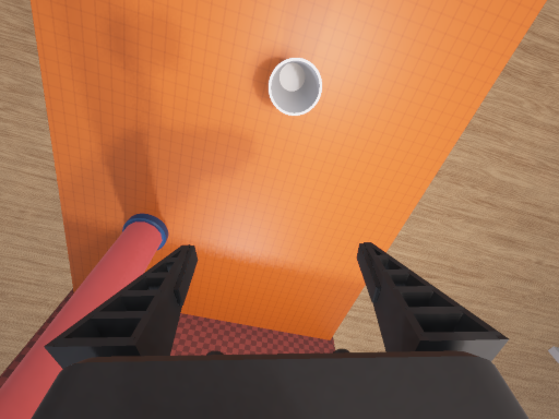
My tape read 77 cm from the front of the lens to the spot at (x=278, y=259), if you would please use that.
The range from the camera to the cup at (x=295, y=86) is 53 cm.
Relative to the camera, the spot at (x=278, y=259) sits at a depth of 77 cm.
